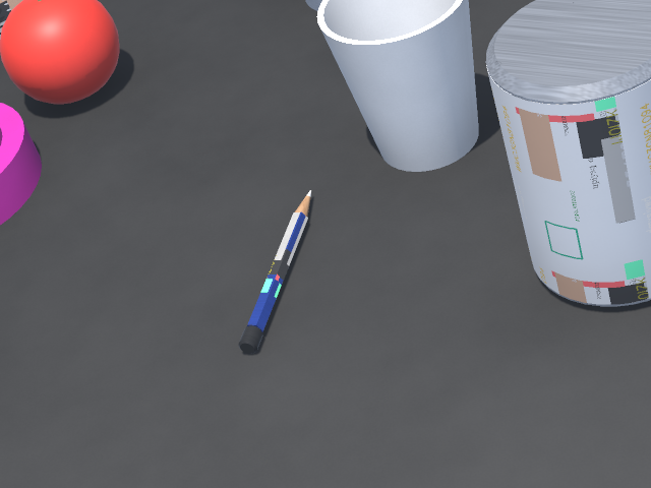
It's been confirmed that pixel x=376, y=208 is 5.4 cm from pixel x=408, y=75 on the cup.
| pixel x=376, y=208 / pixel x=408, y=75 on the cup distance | 5.4 cm. |
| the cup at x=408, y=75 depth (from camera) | 53.2 cm. |
